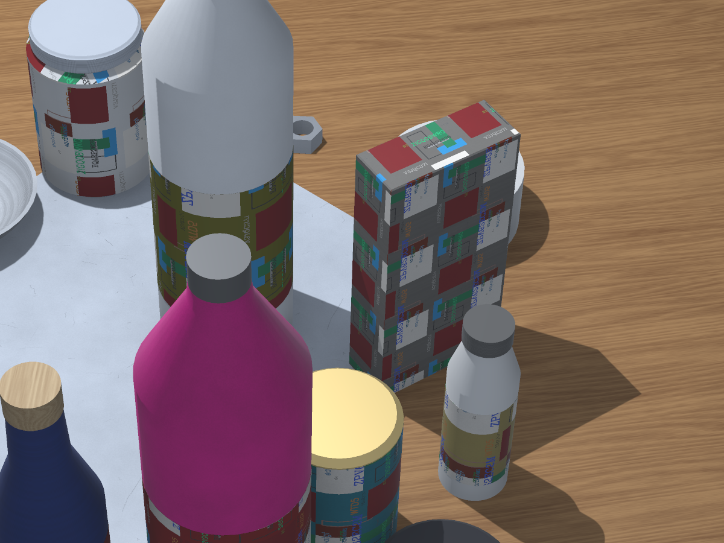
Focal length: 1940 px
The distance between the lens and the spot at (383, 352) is 121.2 cm.
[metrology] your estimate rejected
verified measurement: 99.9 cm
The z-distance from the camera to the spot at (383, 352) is 99.9 cm.
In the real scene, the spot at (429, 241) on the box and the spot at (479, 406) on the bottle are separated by 8.8 cm, point to point.
